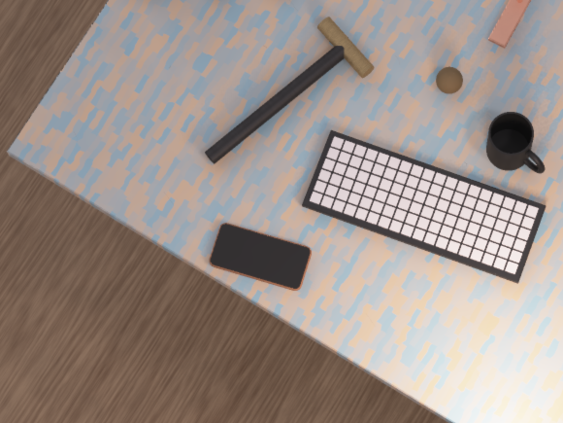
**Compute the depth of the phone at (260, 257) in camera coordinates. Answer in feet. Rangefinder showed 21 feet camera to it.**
21

